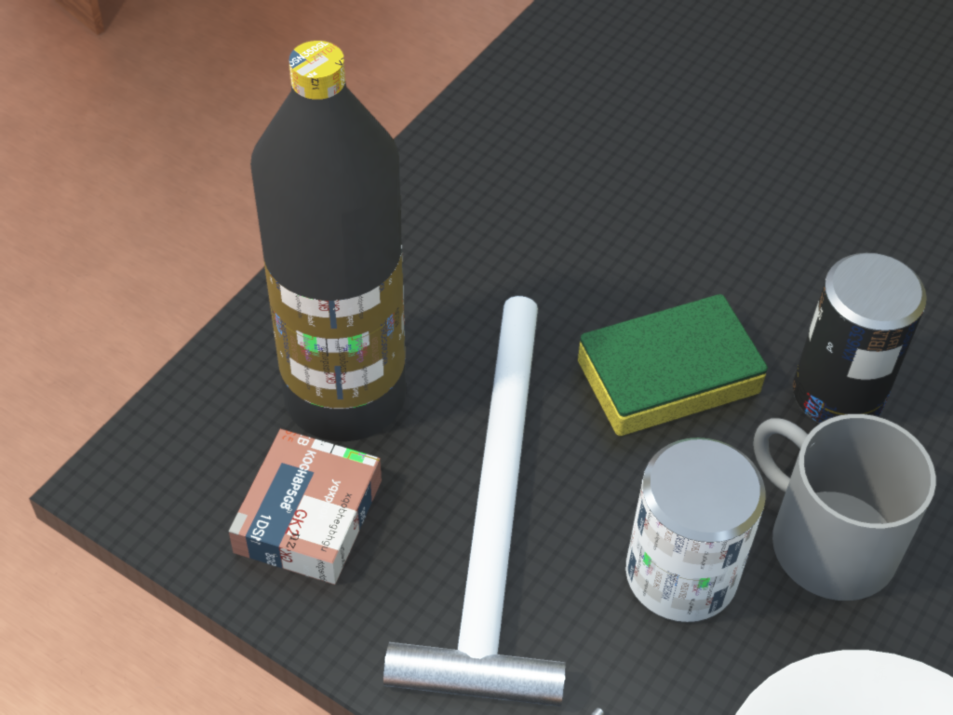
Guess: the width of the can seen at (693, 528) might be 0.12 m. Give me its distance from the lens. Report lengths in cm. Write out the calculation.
Physical size ~ 7.1 cm
Opposite edges: (636, 511), (749, 548)
Apparent size = sqrt((749 - 636)**2 + (548 - 511)**2) = 119 px
Focal length ~ 1490 px
Distance from the camera = focal length * physical size / apparent size = 1490 * 7.1 / 119 = 88.9 cm
